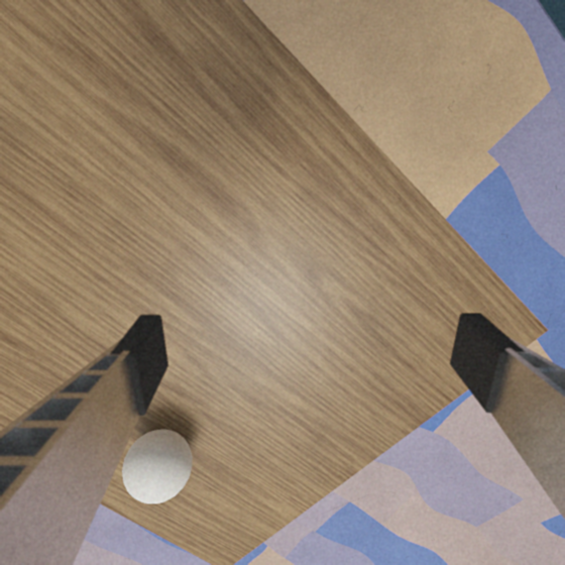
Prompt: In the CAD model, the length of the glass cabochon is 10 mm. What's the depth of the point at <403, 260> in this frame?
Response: It's 204 mm away.

